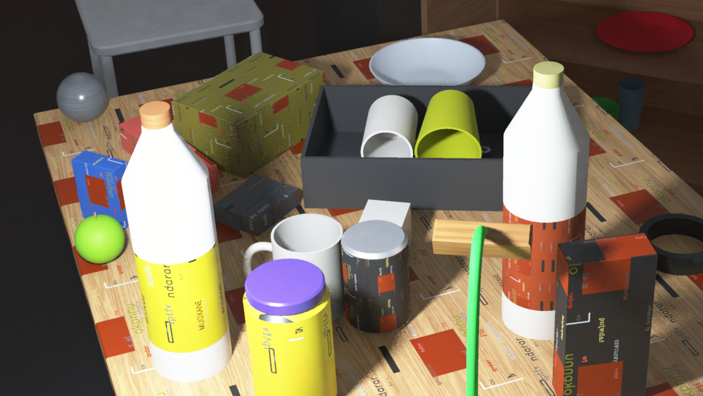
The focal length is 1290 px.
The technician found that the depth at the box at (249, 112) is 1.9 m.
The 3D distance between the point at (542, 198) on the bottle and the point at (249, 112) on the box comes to 0.59 m.
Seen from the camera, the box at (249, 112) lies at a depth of 1.9 m.
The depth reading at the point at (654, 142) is 3.35 m.
